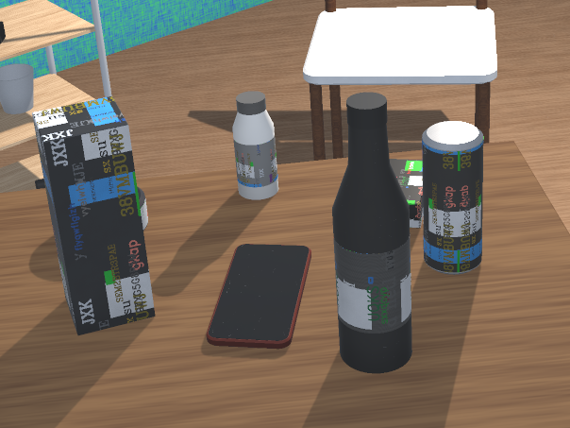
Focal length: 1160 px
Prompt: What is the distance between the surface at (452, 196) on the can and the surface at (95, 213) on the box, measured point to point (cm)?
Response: 31.1 cm

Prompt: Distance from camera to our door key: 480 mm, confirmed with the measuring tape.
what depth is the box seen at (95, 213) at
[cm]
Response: 97.6 cm

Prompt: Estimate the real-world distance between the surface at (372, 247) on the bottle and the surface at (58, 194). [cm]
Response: 26.4 cm

